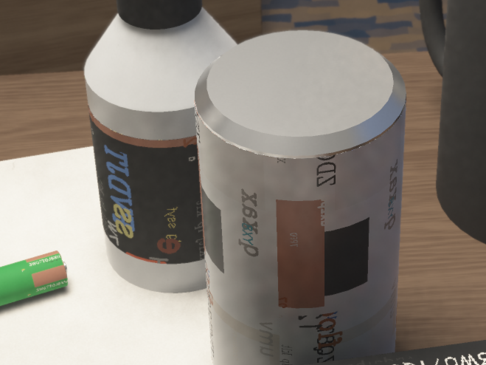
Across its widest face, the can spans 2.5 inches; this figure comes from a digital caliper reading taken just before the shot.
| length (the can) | 4.3 inches |
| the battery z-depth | 21.6 inches |
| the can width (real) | 2.5 inches |
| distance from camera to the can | 17.3 inches |
